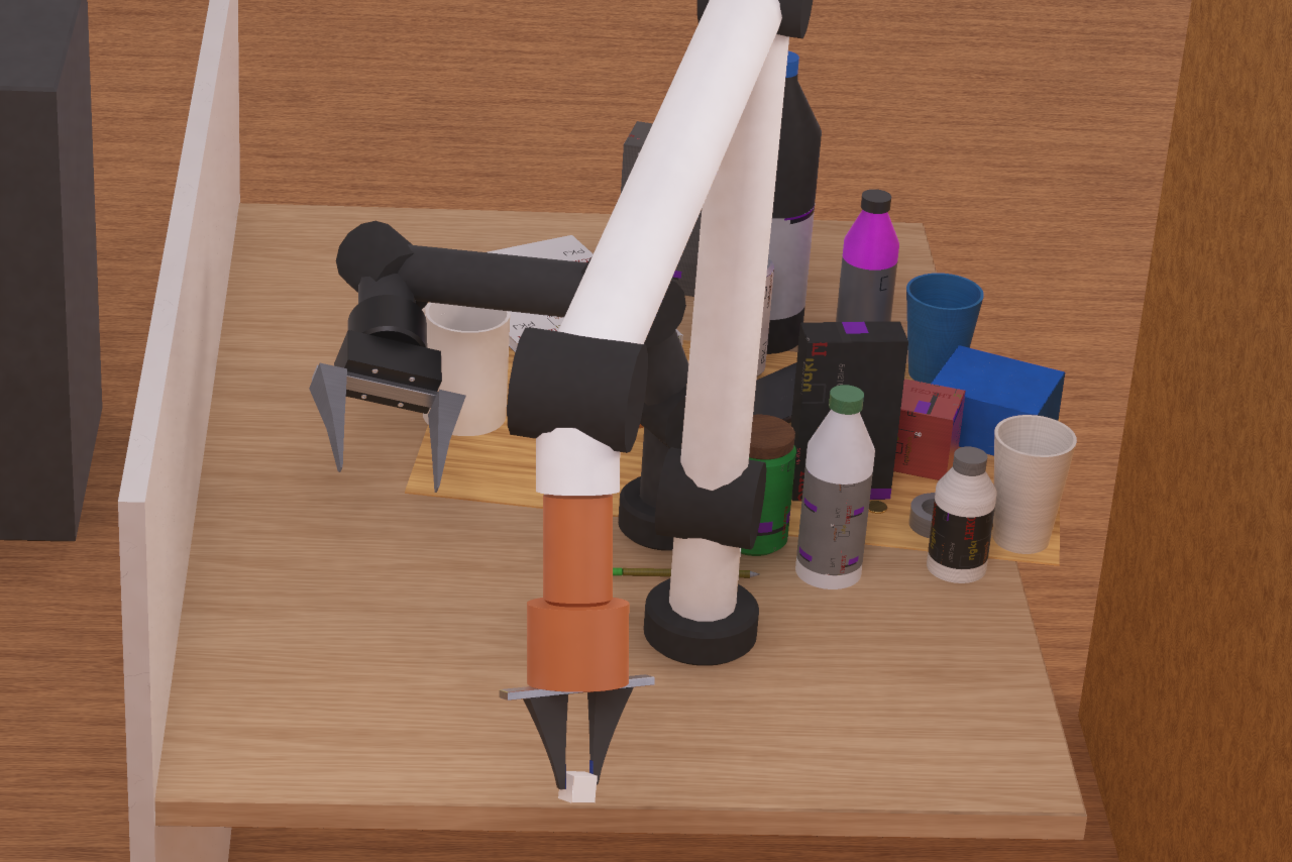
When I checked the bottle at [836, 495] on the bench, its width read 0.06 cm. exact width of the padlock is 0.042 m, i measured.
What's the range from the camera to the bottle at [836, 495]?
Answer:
2.75 m
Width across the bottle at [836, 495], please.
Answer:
About 0.06 m, going by the photo. Is 0.06 cm a typo?
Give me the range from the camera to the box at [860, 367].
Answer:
2.85 m
